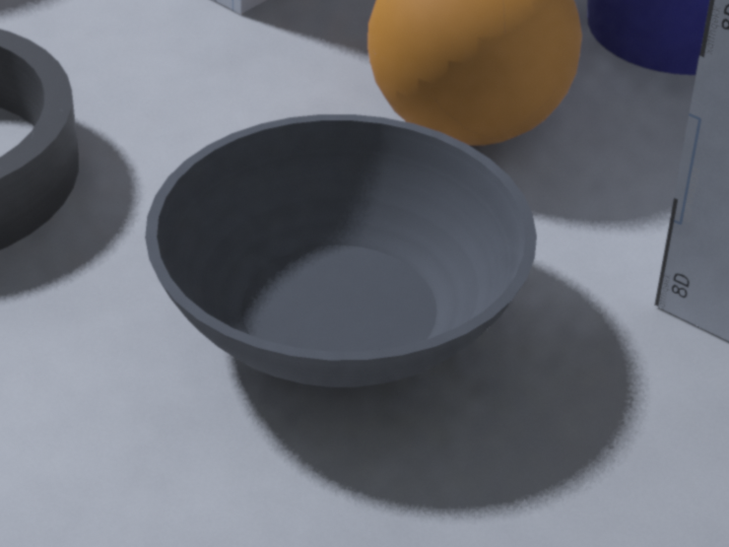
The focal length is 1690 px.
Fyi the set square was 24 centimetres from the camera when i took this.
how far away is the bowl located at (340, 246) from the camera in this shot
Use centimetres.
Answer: ~47.4 centimetres
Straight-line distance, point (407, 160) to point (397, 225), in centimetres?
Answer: ~1.8 centimetres
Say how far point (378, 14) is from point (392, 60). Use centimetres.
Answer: ~1.6 centimetres
